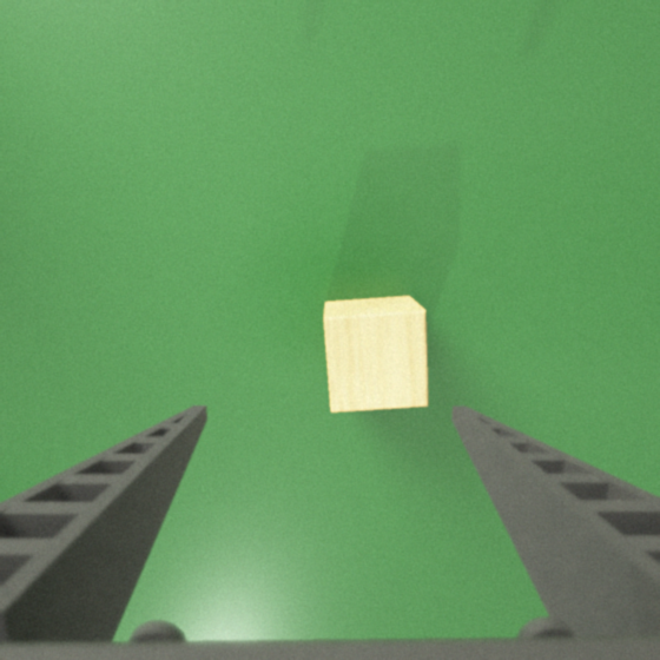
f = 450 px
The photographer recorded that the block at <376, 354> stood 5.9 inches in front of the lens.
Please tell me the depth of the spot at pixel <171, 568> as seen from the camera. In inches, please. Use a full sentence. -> The camera sees the spot at pixel <171, 568> at a depth of 8.2 inches.
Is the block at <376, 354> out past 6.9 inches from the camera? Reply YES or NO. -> NO.
